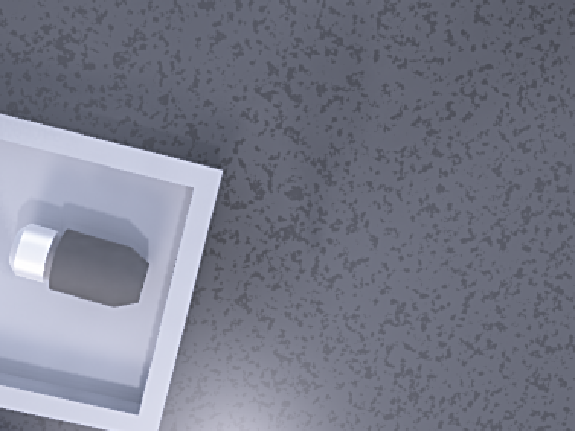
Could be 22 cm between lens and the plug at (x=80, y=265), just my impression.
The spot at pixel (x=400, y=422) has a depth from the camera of 22 cm.
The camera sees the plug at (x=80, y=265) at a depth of 17 cm.
